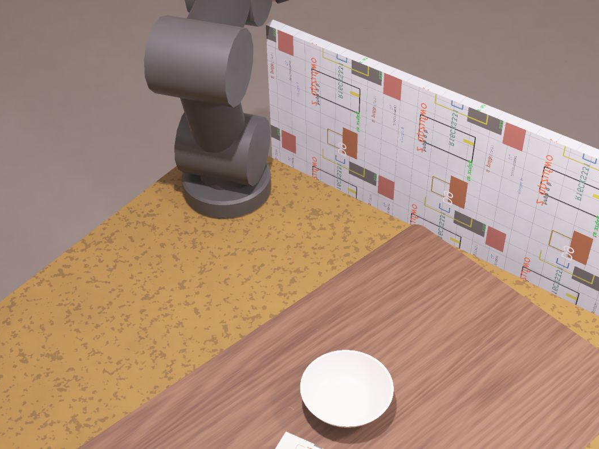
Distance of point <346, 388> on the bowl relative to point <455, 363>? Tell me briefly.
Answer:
Roughly 15 cm in a straight line.
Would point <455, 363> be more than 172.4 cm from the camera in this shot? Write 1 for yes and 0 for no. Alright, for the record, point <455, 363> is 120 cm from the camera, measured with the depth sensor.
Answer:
0
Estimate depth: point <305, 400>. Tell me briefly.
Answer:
That's 112.4 cm.
